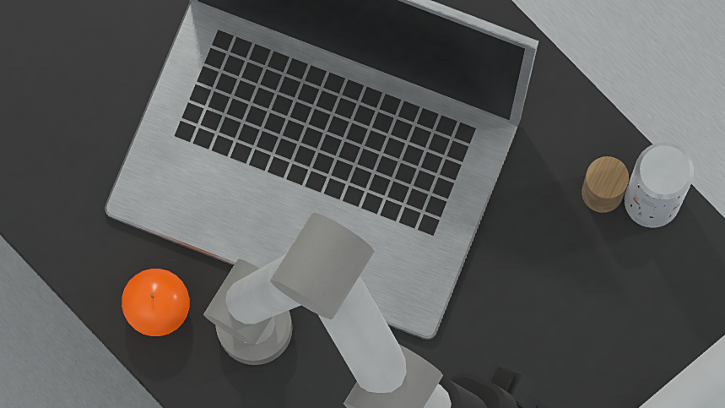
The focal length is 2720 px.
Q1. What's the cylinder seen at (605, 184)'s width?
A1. 4 centimeters

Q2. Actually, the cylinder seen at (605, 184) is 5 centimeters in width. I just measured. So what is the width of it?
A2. 5 centimeters

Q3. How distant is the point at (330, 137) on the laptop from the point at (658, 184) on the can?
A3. 42 centimeters

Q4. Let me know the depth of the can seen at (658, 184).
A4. 314 centimeters

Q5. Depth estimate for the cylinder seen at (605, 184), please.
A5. 323 centimeters

